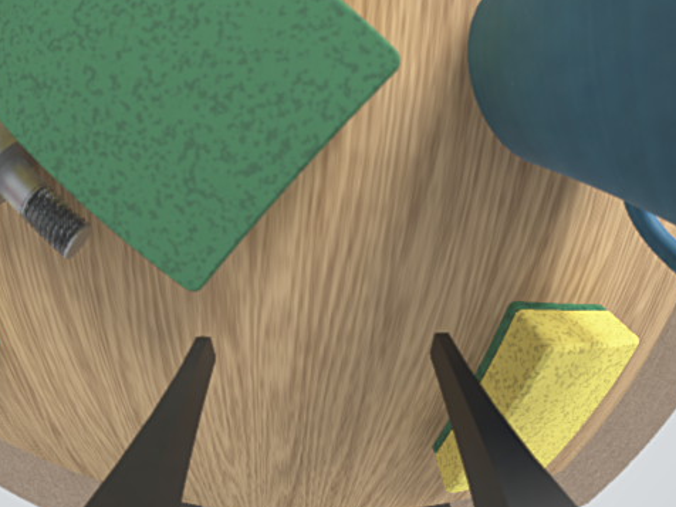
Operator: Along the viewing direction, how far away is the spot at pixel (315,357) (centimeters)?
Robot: around 14 cm
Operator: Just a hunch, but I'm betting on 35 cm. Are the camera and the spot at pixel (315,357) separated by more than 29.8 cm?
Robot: no
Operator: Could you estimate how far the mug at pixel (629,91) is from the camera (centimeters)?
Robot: around 3.9 cm
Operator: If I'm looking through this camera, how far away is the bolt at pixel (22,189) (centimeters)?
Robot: around 7.8 cm
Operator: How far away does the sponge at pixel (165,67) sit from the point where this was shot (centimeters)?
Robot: around 5.5 cm
